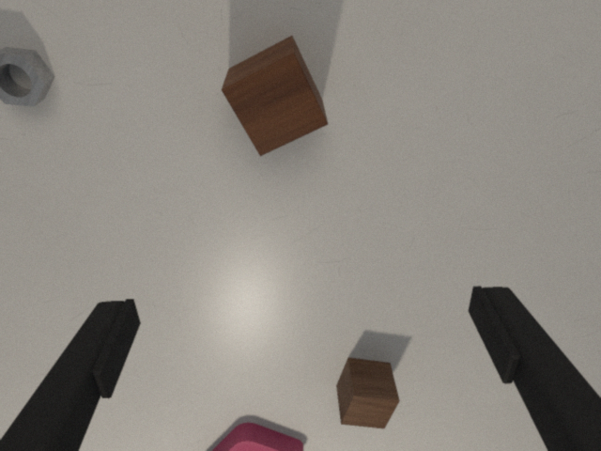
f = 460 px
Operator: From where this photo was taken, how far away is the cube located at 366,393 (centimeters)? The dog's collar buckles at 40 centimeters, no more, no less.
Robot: Looks like 35.2 centimeters.
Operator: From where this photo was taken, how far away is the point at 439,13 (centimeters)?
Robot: Depth: 23.6 centimeters.
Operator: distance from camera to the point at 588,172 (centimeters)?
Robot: 29.1 centimeters, roughly.
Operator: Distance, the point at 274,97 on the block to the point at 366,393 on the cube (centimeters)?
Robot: That's roughly 24 centimeters.
